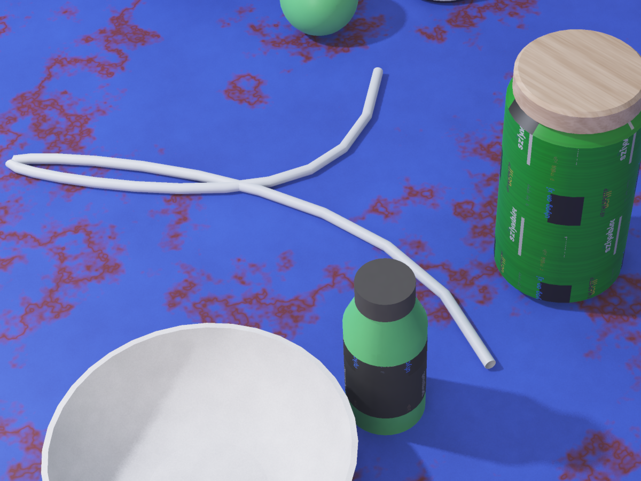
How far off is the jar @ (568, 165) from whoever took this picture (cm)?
Close to 72.4 centimetres.
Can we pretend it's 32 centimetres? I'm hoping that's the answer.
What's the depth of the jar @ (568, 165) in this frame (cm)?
72.4 centimetres from the camera.
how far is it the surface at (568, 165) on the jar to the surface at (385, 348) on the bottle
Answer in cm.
~13.2 centimetres
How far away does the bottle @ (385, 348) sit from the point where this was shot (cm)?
That's 70.1 centimetres.
